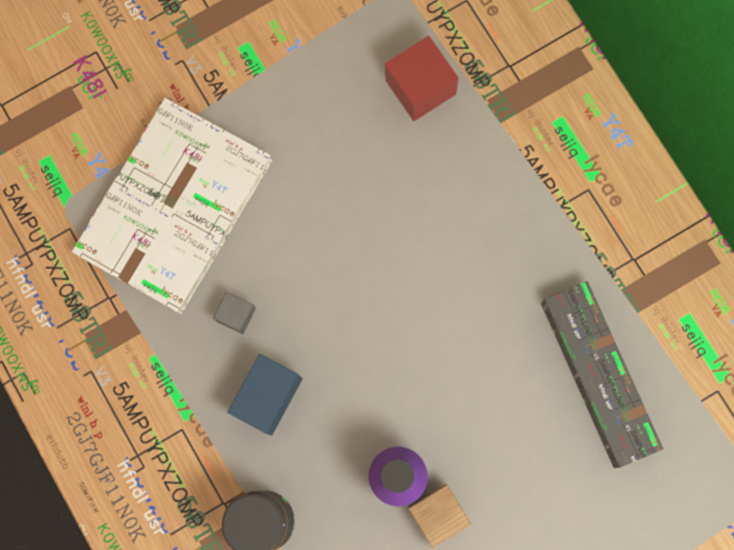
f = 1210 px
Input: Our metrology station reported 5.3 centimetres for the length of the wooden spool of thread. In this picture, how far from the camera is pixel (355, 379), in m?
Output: 1.255 metres
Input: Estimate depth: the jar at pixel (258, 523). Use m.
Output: 1.126 metres
